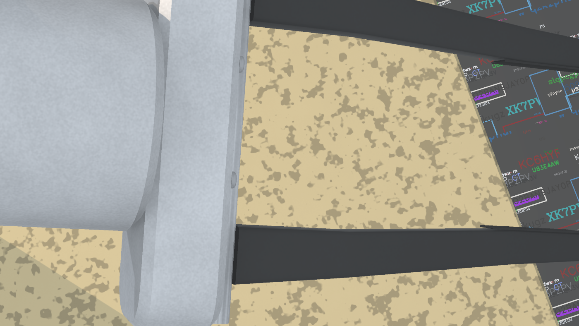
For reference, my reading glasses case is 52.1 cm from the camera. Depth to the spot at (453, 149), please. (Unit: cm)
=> 59.7
